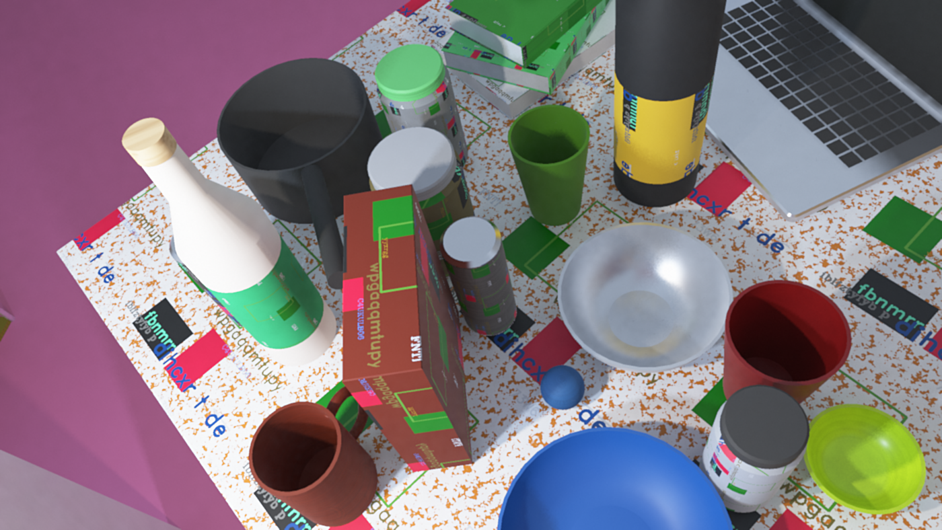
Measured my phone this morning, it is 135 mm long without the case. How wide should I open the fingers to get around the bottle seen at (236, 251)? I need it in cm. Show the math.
Distance from the camera ≈ 57.0 cm
Edges: (192, 271), (261, 208)
Span in the image = √((261 − 192)² + (271 − 208)²) = 93 px
Focal length ≈ 710 px
True span = distance from the camera × span in the image ÷ focal length = 57.0 × 93 ÷ 710 = 7.5 cm
